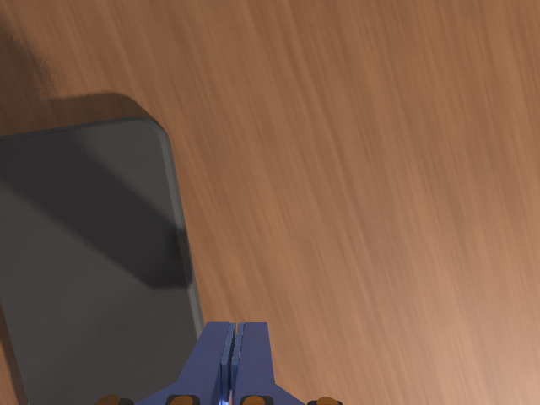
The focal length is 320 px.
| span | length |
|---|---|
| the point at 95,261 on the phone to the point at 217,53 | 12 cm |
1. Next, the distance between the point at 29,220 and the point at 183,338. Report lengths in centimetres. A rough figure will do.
About 10 cm.
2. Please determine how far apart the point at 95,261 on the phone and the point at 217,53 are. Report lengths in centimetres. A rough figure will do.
12 cm.
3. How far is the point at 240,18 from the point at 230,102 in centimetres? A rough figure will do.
About 4 cm.
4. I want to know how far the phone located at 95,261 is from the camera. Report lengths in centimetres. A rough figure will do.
About 16 cm.
